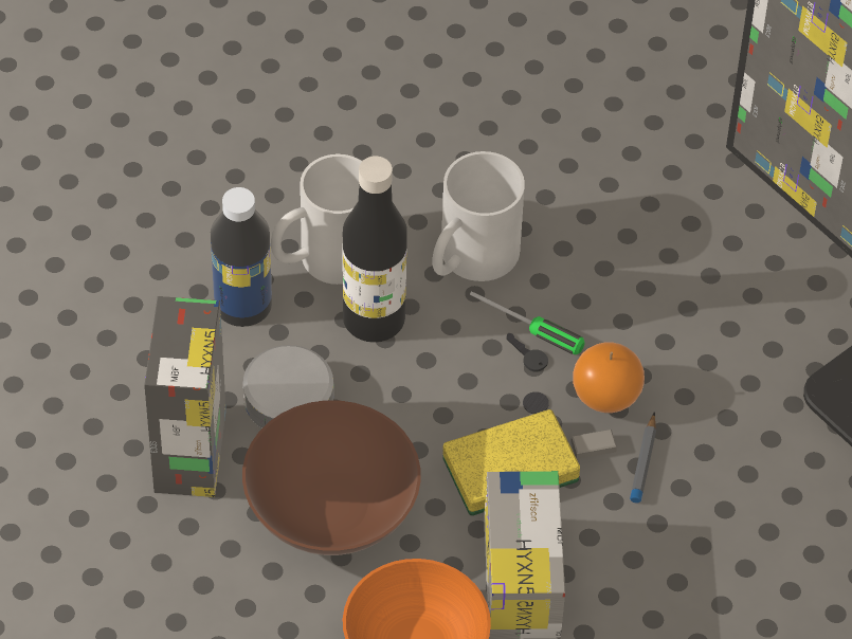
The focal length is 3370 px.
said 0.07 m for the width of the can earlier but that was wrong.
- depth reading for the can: 3.16 m
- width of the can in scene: 0.08 m
